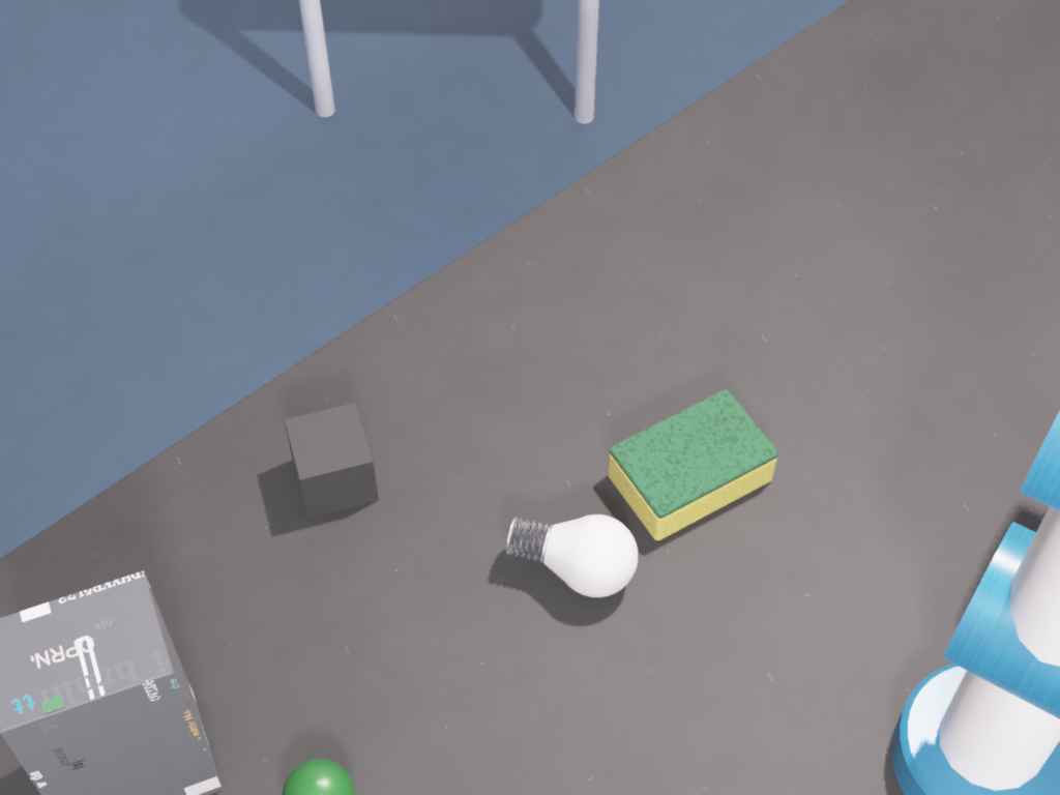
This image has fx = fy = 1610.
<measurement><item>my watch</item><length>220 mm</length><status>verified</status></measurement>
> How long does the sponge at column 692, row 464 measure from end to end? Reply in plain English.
The longest visible dimension of the sponge at column 692, row 464 is 101 mm.
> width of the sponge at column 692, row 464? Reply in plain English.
The width of the sponge at column 692, row 464 is 69 mm.
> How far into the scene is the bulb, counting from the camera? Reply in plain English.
The depth of the bulb is 1013 mm.
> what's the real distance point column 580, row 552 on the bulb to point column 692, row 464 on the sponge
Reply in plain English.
The Euclidean distance from point column 580, row 552 on the bulb to point column 692, row 464 on the sponge measures 106 mm.
